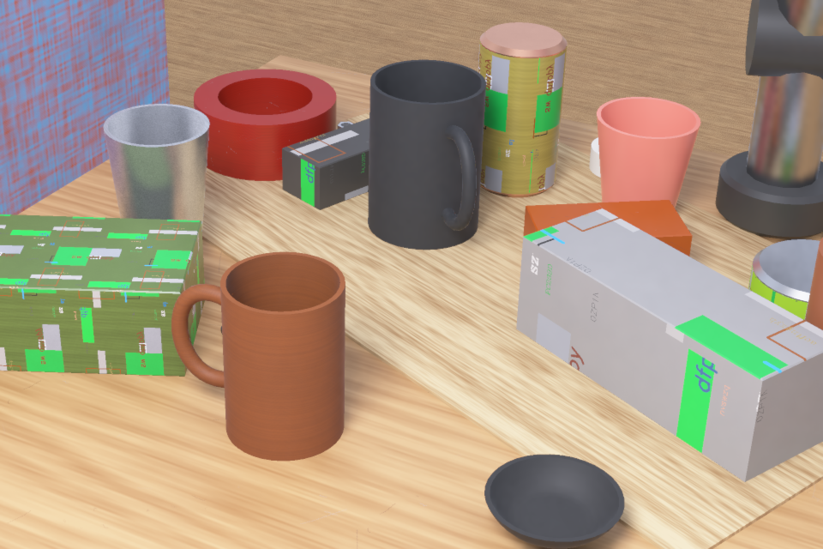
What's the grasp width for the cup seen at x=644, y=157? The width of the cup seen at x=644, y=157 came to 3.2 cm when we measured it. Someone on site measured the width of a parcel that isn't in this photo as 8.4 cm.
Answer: 3.2 cm.
